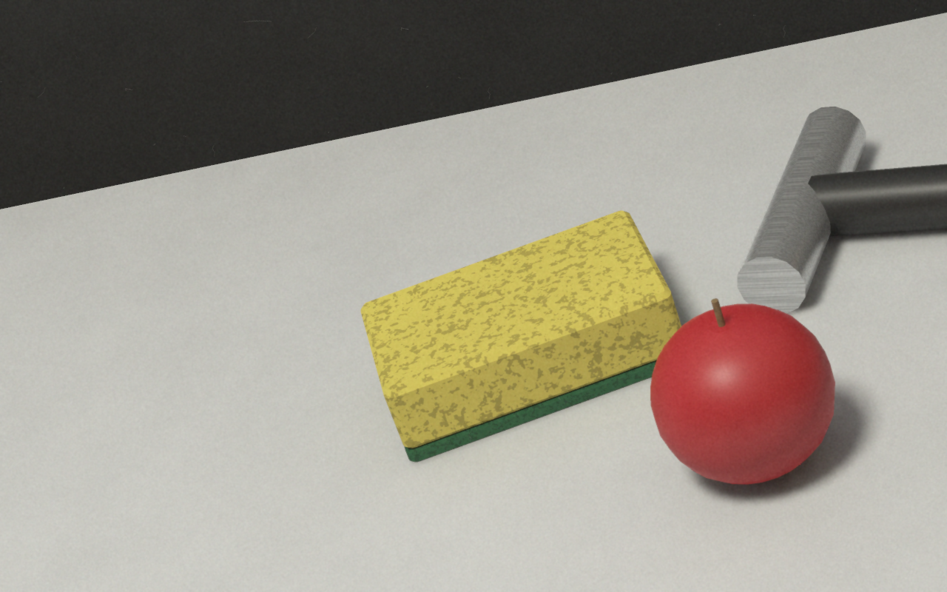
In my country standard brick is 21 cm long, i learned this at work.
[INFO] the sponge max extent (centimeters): 11.3
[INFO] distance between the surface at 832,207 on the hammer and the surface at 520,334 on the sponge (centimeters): 13.7
